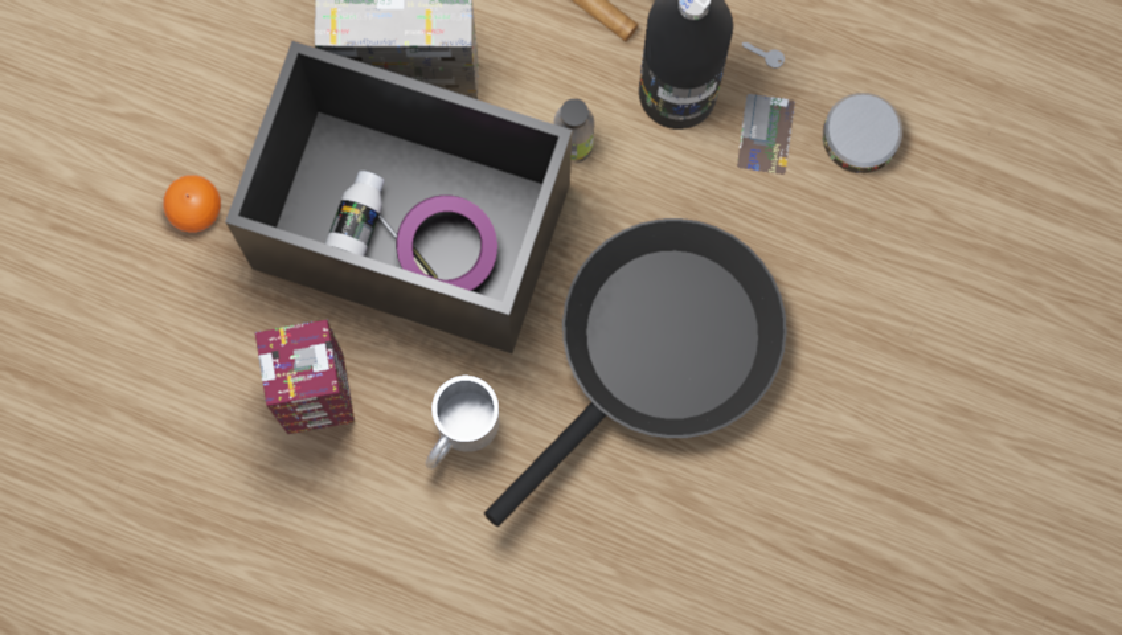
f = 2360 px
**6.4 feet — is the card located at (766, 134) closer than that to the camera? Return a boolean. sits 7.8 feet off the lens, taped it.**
false

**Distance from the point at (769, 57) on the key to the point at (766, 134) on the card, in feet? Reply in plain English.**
Straight line: 0.3 feet.

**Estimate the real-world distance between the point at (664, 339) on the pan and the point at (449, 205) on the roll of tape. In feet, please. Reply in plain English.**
0.8 feet

